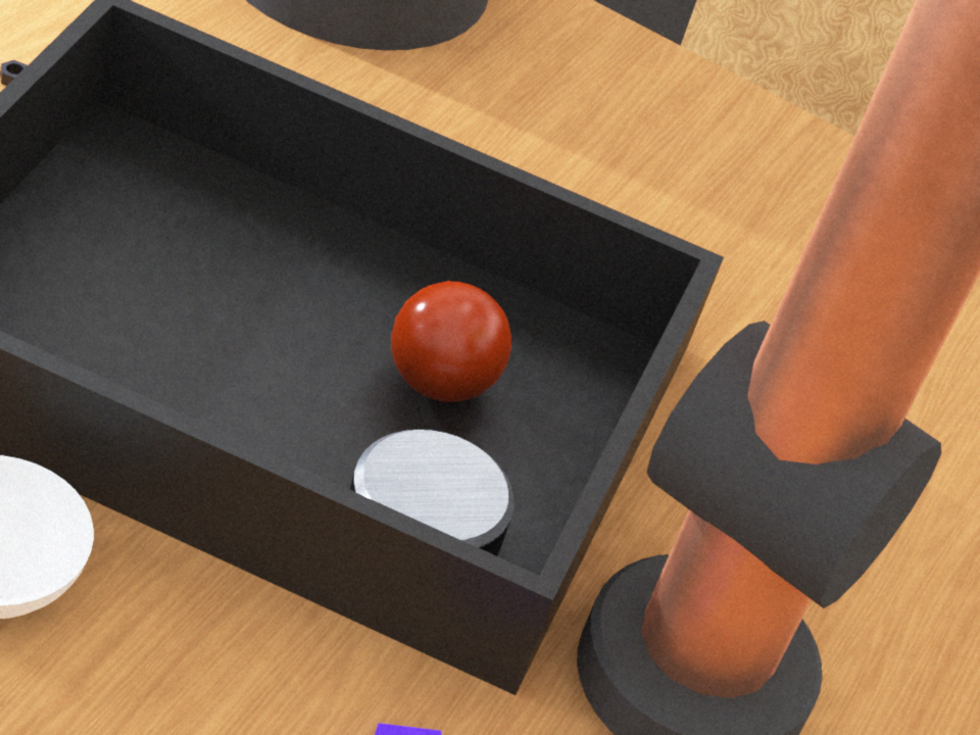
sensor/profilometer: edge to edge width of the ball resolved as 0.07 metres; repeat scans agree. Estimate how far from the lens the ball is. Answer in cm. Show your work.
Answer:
Actual span = 7.0 cm (as stated)
Endpoints: (391, 341), (510, 341)
Span in the image = 510 − 391 = 119 px
Focal length ≈ 2280 px
Distance = focal length × actual span / span in the image = 2280 × 7.0 / 119 = 134.1 cm
